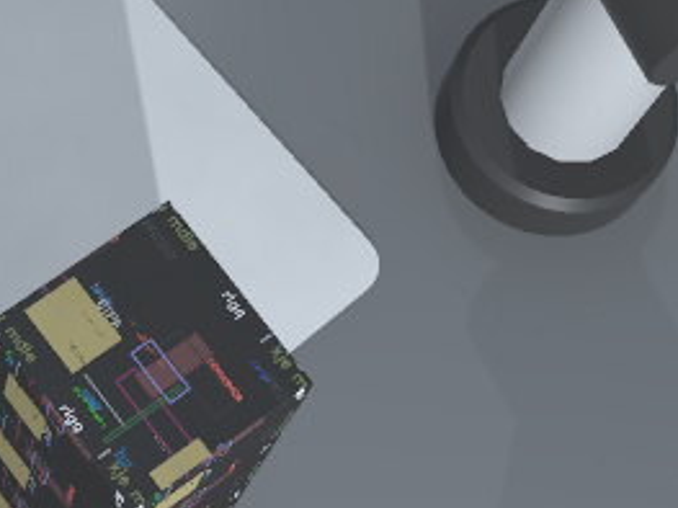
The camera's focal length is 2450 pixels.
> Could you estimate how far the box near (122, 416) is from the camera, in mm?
726 millimeters
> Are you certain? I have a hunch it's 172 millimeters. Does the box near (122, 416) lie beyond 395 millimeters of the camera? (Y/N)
Y
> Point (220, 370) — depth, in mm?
737 millimeters
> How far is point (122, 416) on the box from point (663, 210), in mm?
344 millimeters
